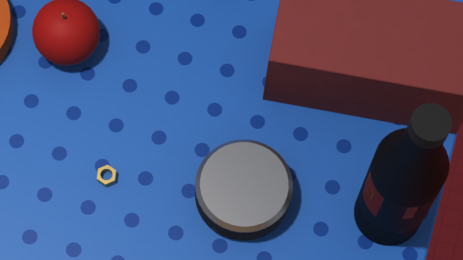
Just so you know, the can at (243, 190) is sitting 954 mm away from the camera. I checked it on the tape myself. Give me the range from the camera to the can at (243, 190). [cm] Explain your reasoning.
Distance from the camera = 95.4 cm (as stated)
No estimate is needed, so the answer is 95.4 cm.
